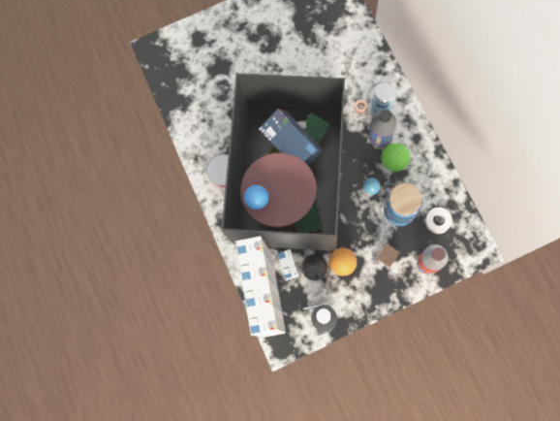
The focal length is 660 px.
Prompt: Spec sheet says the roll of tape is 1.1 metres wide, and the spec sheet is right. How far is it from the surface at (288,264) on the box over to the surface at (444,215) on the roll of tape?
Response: ~0.41 metres

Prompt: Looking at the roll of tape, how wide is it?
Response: I think there's been a mix-up: it looks like 0.06 metres, not 1.1 metres.

